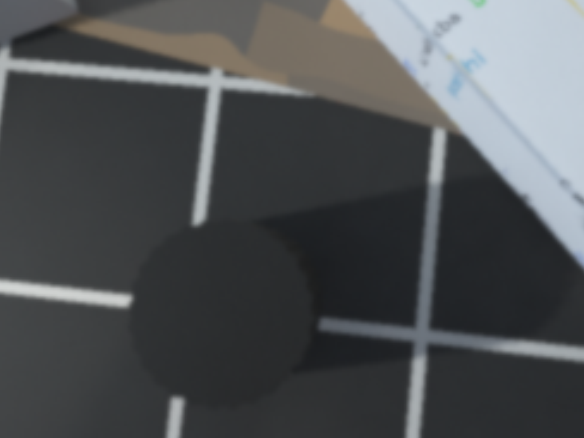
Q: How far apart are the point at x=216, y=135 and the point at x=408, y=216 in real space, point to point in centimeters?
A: 4.4 cm
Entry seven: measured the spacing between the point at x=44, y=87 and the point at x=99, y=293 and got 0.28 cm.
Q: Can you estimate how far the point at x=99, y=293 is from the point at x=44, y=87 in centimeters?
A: Roughly 4.7 cm. The 0.28 cm figure must have the wrong number or unit.
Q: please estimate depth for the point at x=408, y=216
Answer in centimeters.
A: 13.9 cm
